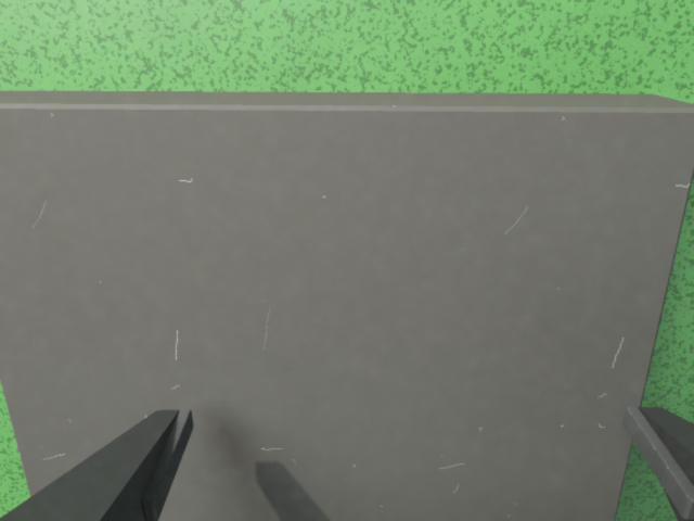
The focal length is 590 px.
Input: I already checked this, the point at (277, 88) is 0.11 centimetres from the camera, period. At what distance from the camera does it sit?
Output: About 12.8 centimetres, going by the photo. Is 0.11 centimetres a typo?
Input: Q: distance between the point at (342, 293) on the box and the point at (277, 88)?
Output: Around 4.7 centimetres.
